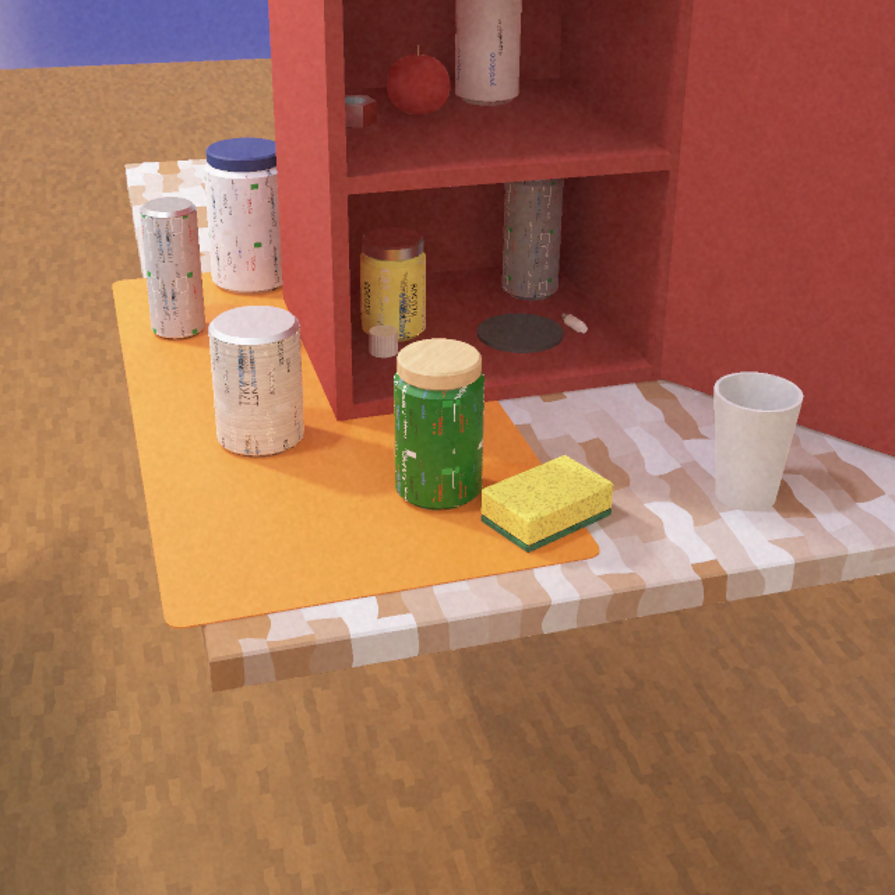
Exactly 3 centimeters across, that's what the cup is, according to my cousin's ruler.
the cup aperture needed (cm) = 3
